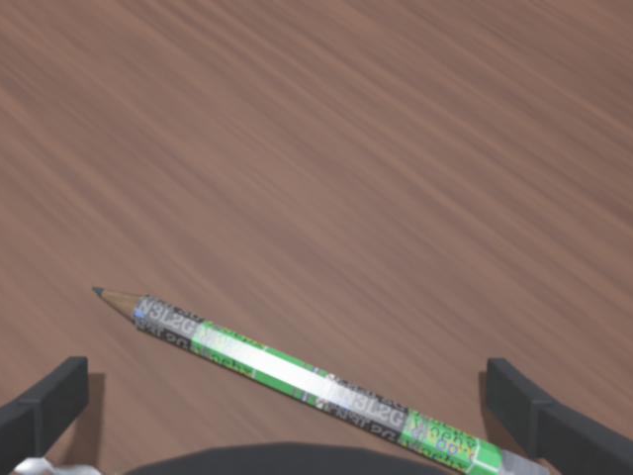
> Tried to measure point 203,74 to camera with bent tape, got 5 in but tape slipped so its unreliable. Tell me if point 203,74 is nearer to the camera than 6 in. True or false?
False.
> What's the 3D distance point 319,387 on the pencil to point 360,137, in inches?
3
